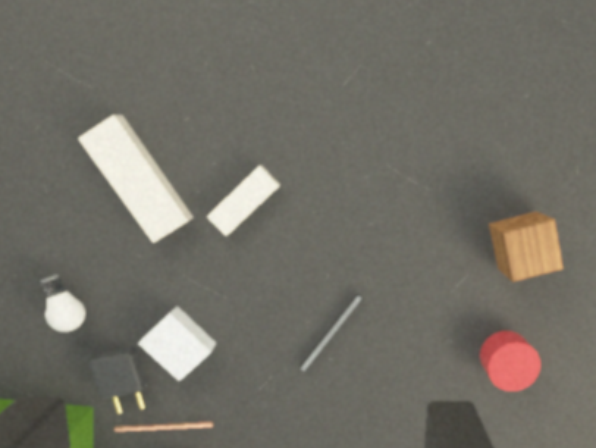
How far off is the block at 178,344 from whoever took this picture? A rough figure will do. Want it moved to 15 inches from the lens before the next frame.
Somewhere near 17 inches.
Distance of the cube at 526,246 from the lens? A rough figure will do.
The camera is 15 inches from the cube at 526,246.
